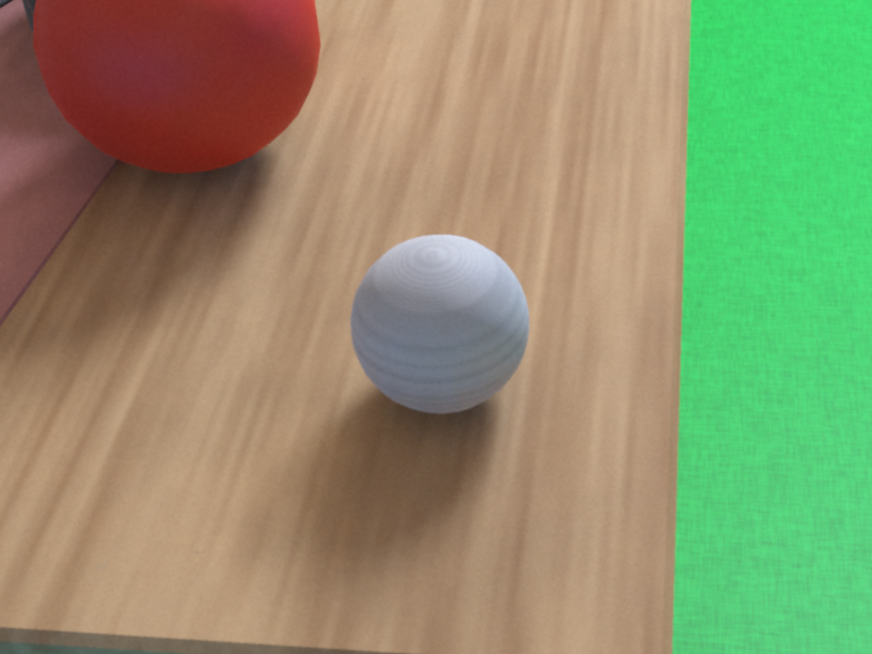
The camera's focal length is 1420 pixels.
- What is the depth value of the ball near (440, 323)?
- Roughly 29.8 cm from the viewpoint.
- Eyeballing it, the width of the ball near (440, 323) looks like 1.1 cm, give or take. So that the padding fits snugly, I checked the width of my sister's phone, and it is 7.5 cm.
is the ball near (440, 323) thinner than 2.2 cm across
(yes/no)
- no
